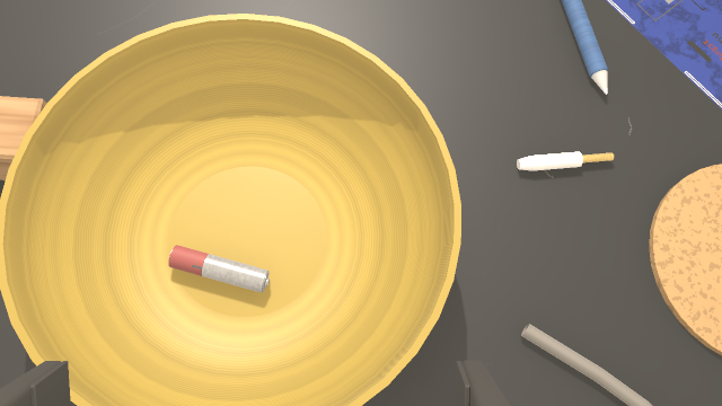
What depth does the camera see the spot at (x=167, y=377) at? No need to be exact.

26 cm.

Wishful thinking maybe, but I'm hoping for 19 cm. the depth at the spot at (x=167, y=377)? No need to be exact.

26 cm.

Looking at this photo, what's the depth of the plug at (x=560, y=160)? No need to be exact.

31 cm.

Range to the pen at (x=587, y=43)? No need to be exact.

33 cm.

